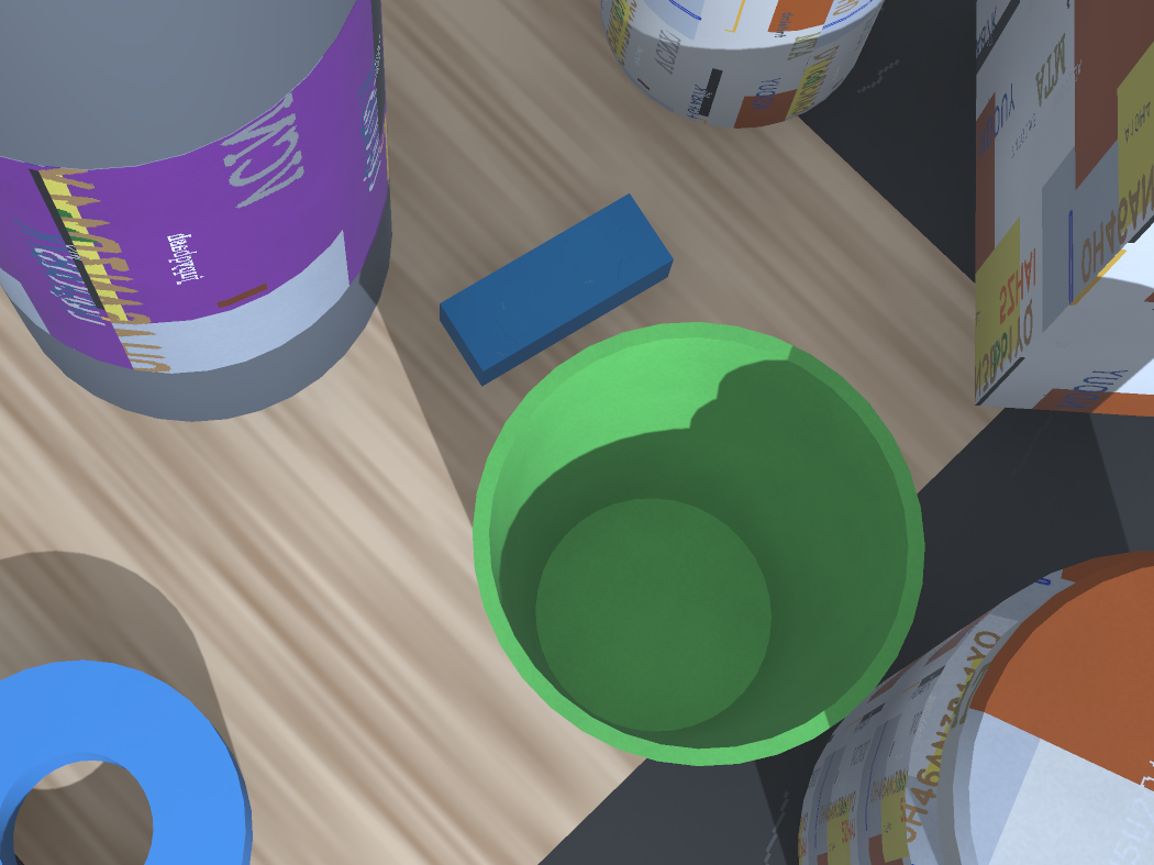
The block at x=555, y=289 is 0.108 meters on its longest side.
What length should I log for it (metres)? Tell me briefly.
It's 0.108 meters long.
